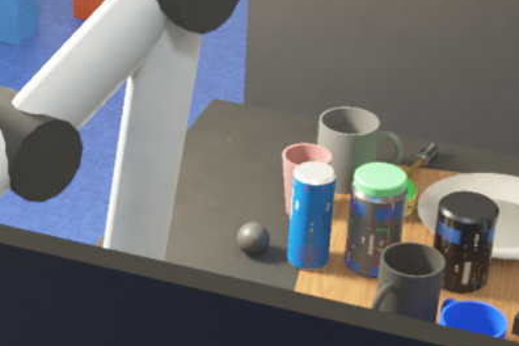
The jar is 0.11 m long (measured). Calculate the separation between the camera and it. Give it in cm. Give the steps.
True size = 11.0 cm, as given
Edges: (368, 277), (383, 162)
Size in pixels = √((383 − 368)² + (277 − 162)²) = 116 px
Focal length ≈ 1350 px
Distance = focal length × true size ÷ size in pixels = 1350 × 11.0 ÷ 116 = 128.0 cm
